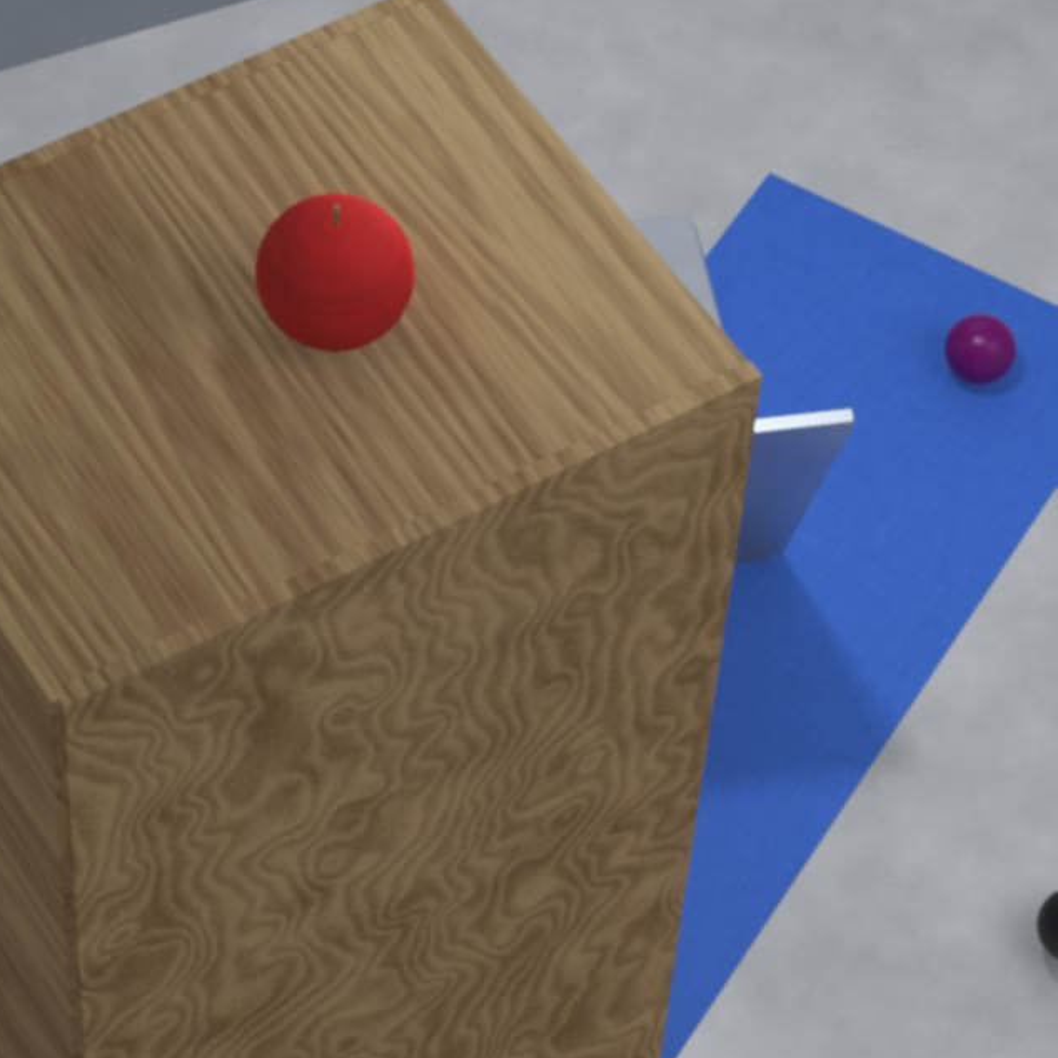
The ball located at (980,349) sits 2.4 metres from the camera.
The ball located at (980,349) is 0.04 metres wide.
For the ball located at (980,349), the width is 0.04 metres.
